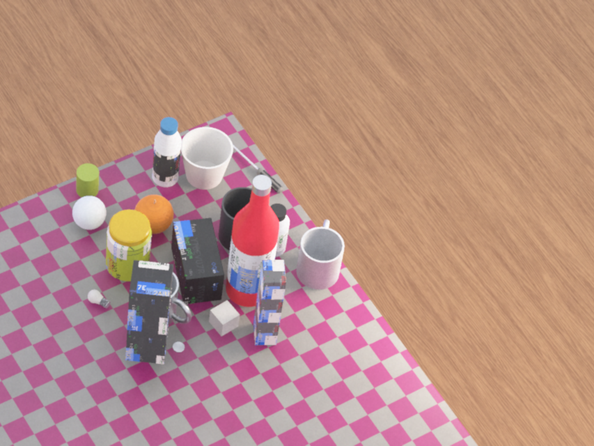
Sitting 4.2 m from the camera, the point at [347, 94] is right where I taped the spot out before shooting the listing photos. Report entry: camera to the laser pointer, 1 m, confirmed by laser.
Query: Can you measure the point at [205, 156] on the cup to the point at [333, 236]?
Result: 0.27 m
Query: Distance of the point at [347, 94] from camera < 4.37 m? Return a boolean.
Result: true
